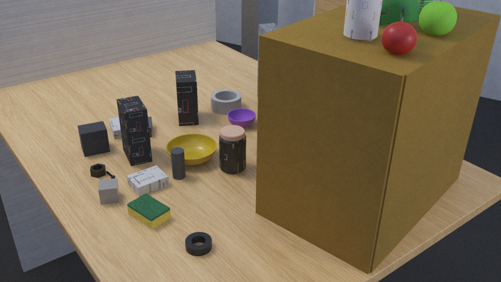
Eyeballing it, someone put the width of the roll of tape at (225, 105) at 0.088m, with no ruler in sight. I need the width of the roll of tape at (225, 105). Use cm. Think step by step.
Depth ≈ 170.4 cm
Edges: (210, 102), (241, 102)
Size in the image = 241 - 210 = 31 px
Focal length ≈ 500 px
Physical size = depth * size in the image / focal length = 170.4 * 31 / 500 = 10.6 cm
